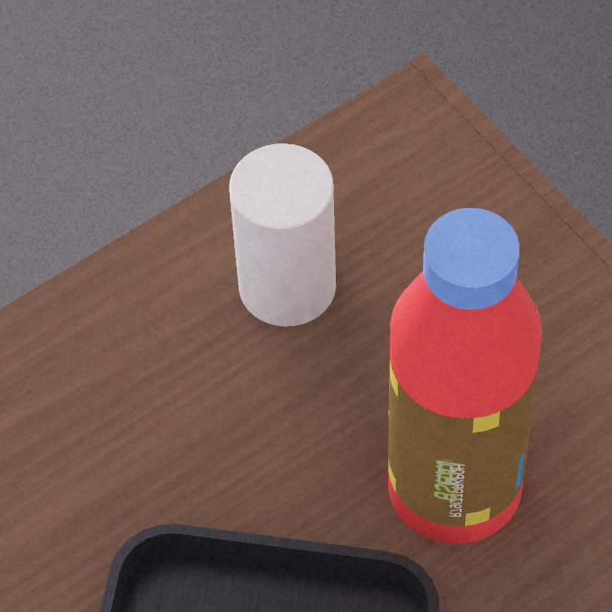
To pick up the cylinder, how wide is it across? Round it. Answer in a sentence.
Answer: The physical width of the cylinder comes out to 4 cm.
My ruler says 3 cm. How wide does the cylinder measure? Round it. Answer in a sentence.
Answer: Edge to edge, the cylinder spans 3 cm.
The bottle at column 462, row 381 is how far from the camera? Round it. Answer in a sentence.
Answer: The bottle at column 462, row 381 is at a depth of 57 cm.
